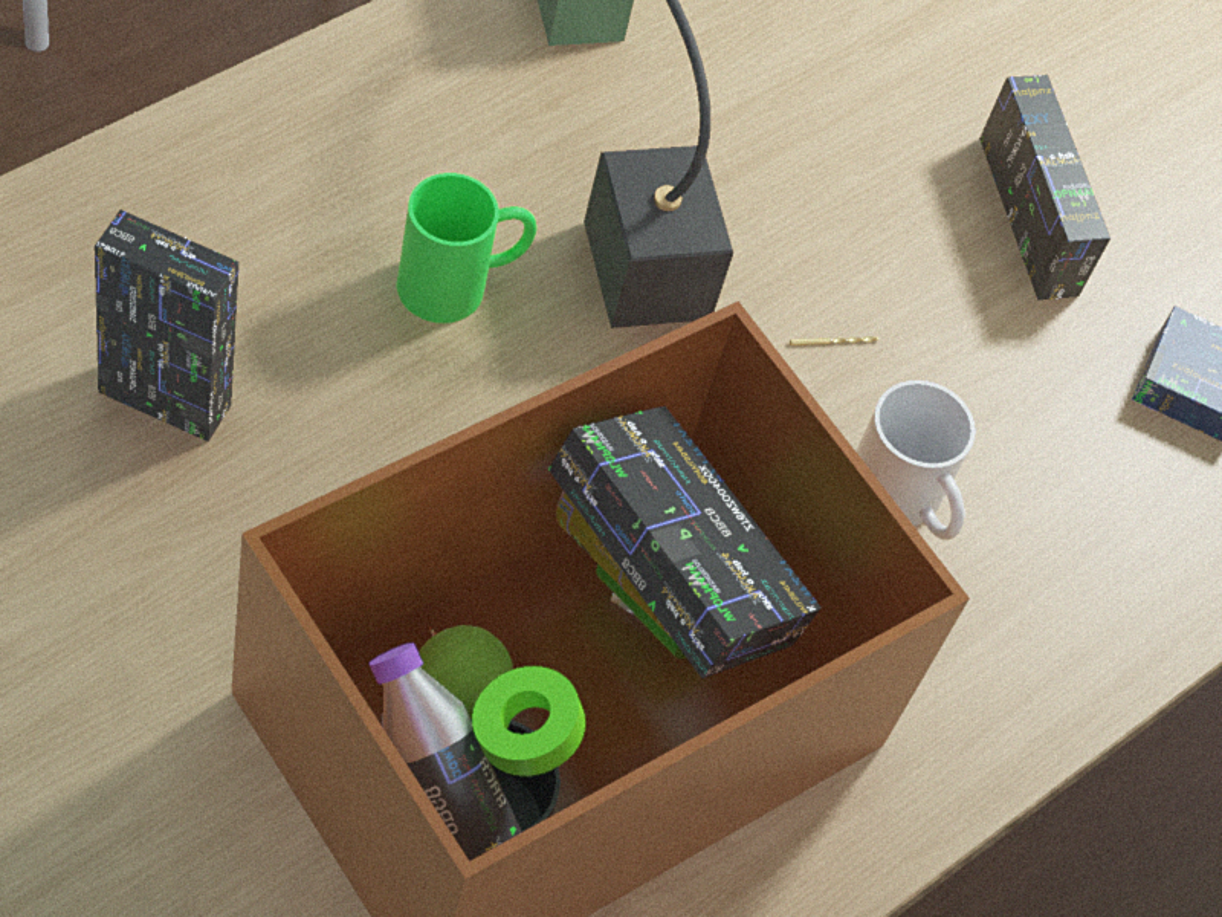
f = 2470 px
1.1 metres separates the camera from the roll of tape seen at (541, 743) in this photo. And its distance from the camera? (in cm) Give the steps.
Distance ≈ 110.0 cm (from the question)
So the depth is 110.0 cm.
